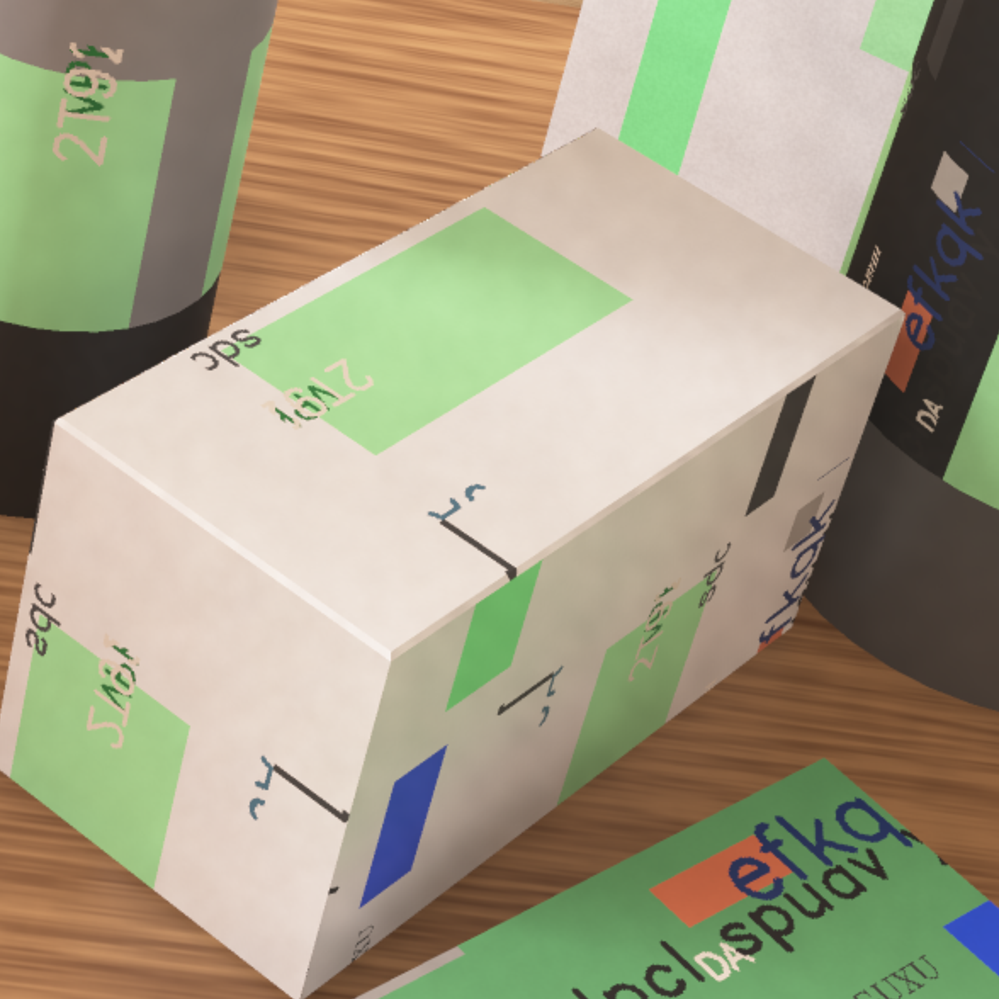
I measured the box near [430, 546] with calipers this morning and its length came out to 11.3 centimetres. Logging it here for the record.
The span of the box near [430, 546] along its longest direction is 11.3 centimetres.
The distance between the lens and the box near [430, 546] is 35.3 centimetres.
